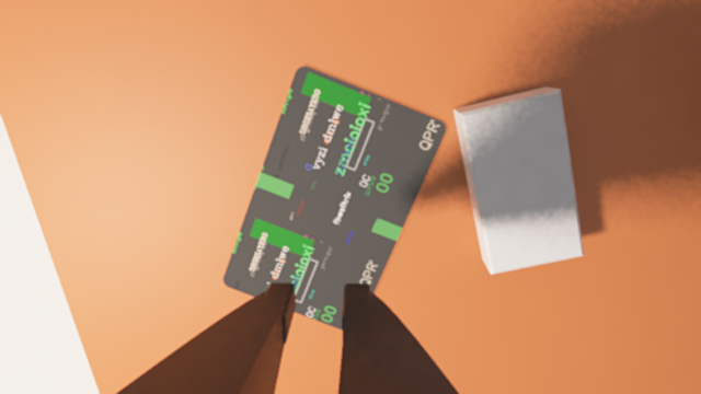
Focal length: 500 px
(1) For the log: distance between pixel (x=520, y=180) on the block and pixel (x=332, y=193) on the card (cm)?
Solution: approx. 6.3 centimeters
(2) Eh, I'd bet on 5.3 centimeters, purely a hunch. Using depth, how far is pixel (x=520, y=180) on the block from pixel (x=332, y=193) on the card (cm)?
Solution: approx. 6.3 centimeters
